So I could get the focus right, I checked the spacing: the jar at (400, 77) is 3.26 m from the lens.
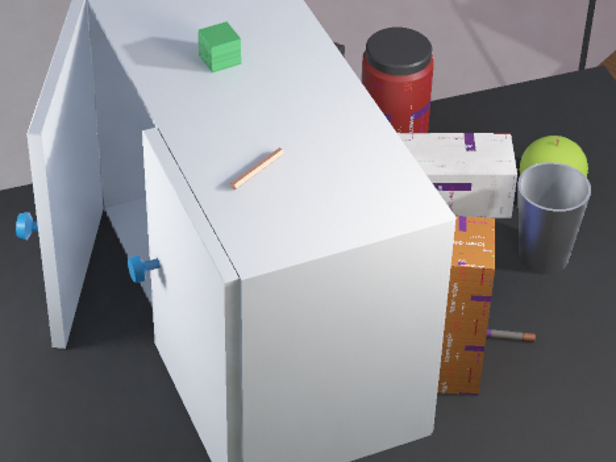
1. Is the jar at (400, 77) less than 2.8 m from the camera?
no
